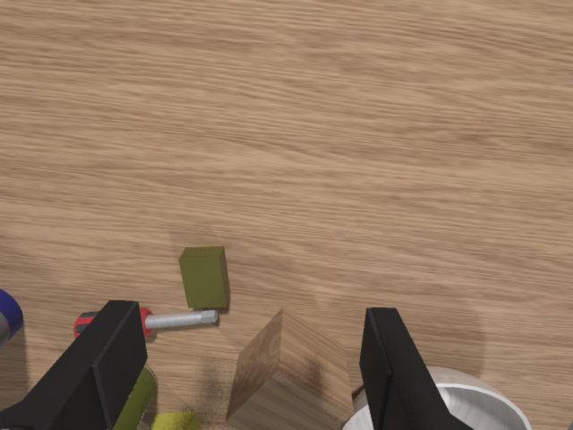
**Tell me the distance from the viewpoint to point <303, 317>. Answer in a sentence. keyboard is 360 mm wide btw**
I'd say 283 mm.

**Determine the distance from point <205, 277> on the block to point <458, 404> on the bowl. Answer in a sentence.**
It comes to 244 mm.

